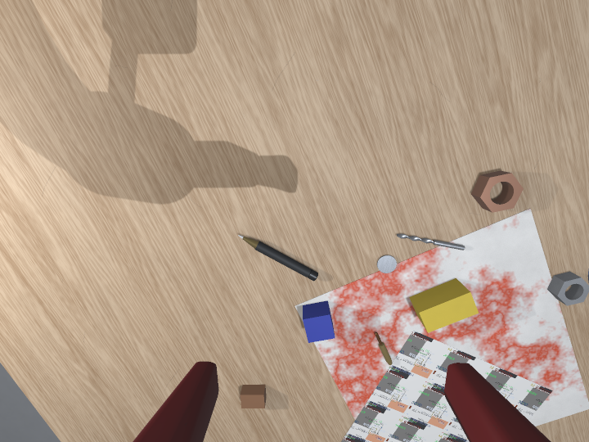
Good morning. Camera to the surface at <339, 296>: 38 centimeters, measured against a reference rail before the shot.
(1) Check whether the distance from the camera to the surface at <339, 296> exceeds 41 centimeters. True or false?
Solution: false
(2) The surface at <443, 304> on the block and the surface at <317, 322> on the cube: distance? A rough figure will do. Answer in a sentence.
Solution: The segment joining the surface at <443, 304> on the block and the surface at <317, 322> on the cube has a length of 13 centimeters.
